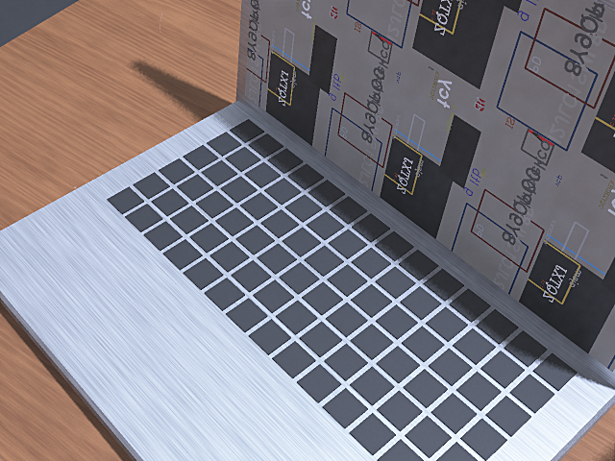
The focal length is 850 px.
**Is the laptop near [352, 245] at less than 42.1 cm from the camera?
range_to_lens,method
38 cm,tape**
Yes

